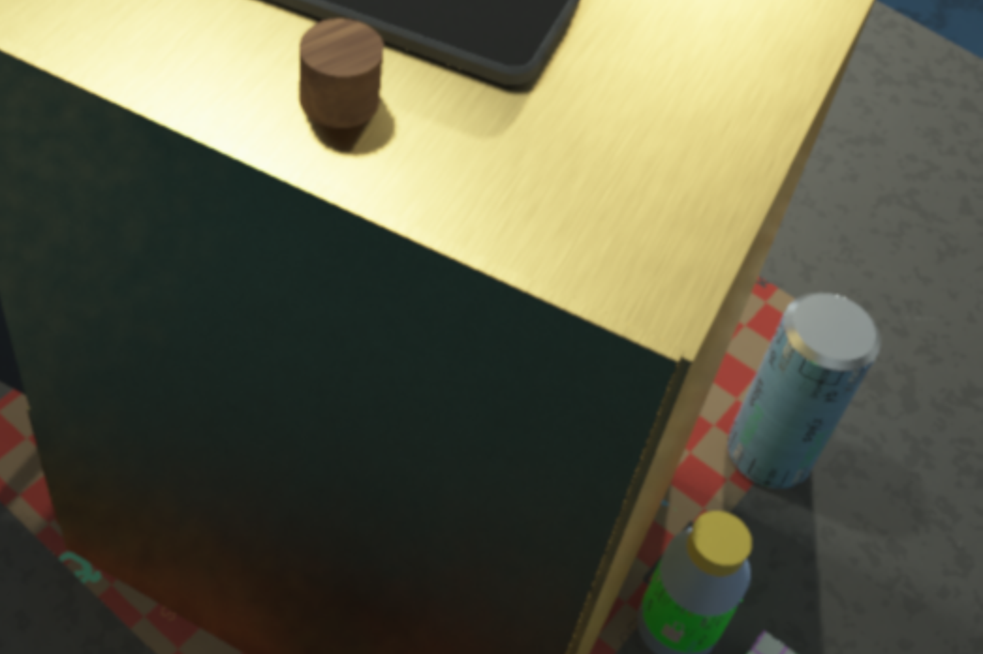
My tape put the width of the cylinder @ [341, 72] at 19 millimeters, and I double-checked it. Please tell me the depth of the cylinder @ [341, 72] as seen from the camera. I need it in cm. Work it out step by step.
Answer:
True size = 1.9 cm, as given
Endpoints: (299, 73), (380, 73)
Size in pixels = 380 - 299 = 81 px
Focal length ≈ 1340 px
Depth = focal length * true size / size in pixels = 1340 * 1.9 / 81 = 31.4 cm
